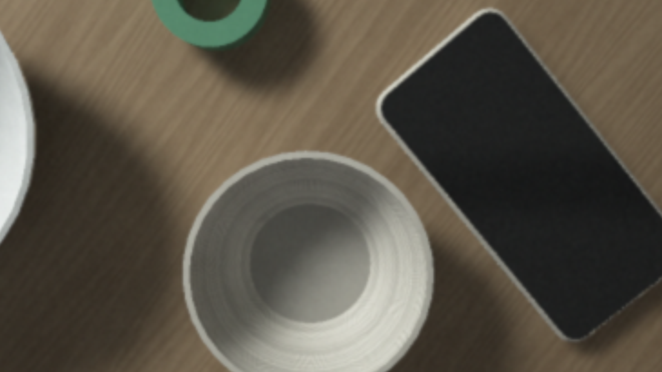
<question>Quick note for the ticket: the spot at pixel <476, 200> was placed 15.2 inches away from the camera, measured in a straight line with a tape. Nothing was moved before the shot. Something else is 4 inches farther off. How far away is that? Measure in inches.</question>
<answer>19.2</answer>
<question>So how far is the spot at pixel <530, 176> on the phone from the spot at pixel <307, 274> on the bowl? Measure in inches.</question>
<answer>5.1</answer>
